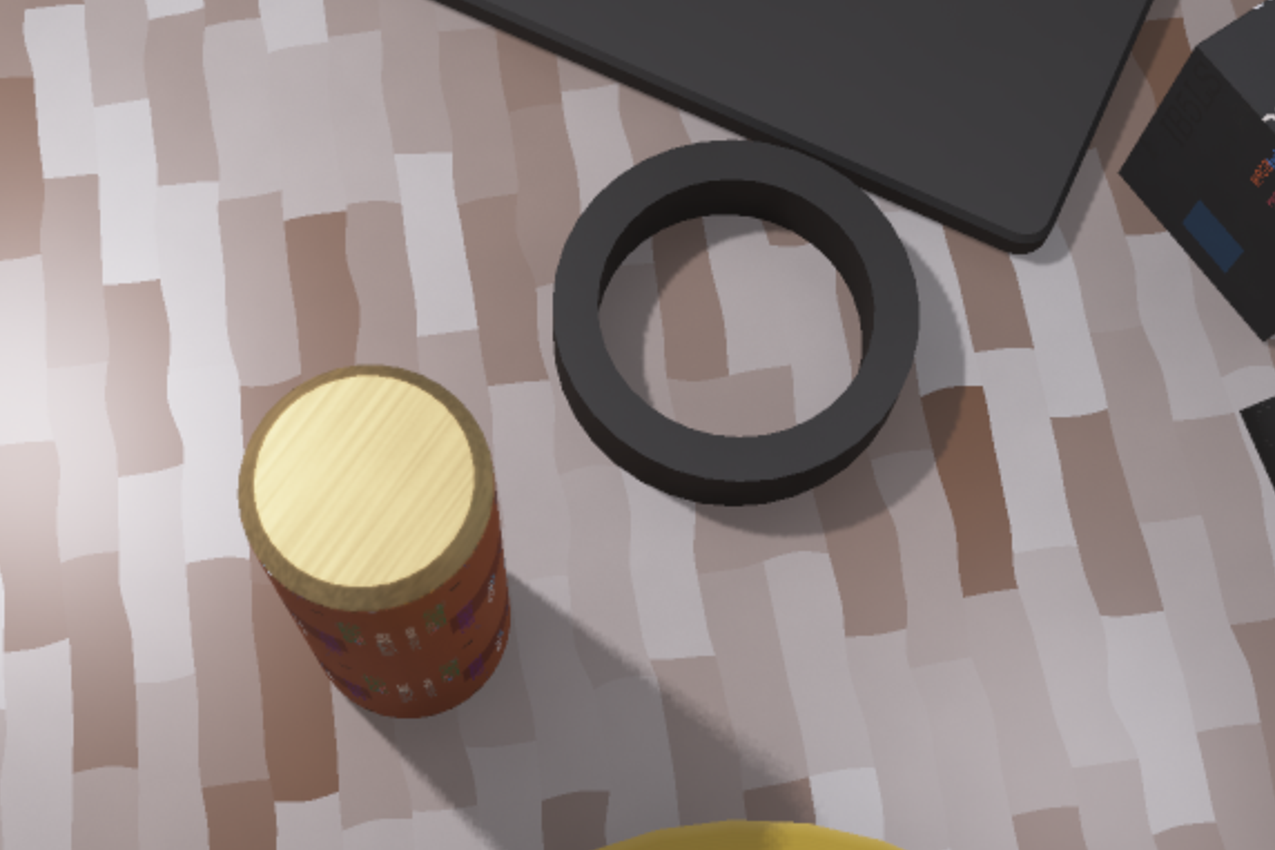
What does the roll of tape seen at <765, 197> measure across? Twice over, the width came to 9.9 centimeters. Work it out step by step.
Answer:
True size = 9.9 cm (from the question)
So the width is 9.9 cm.
